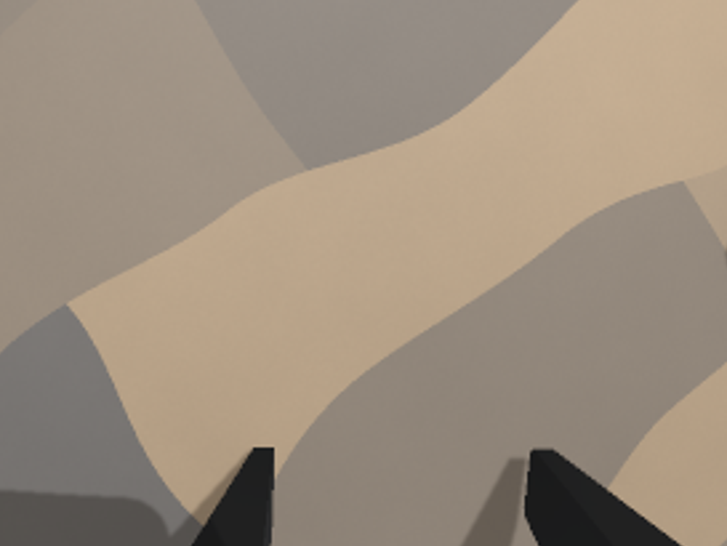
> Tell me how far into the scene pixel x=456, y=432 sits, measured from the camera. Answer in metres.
about 0.145 meters
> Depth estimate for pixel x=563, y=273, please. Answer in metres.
about 0.142 meters
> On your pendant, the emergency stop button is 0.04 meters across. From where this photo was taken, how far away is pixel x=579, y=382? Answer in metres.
about 0.147 meters
